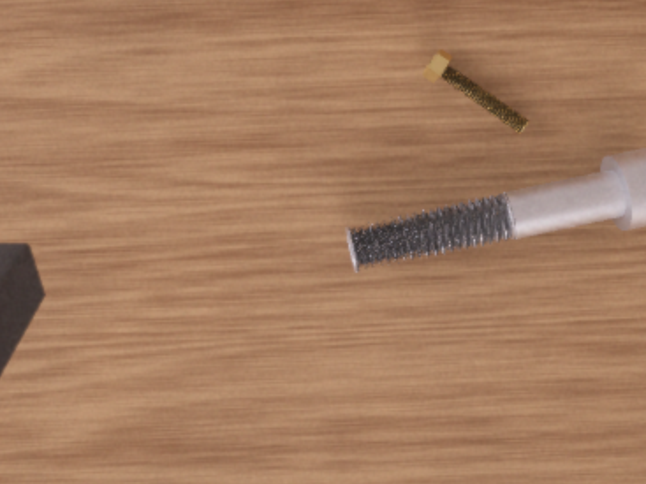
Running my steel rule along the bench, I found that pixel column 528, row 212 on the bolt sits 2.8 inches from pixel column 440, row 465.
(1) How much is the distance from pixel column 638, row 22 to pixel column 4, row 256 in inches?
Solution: 6.1 inches
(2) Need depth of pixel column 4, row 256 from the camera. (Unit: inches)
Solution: Depth: 3.2 inches.
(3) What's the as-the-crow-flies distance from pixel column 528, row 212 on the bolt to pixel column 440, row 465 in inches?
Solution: 2.8 inches
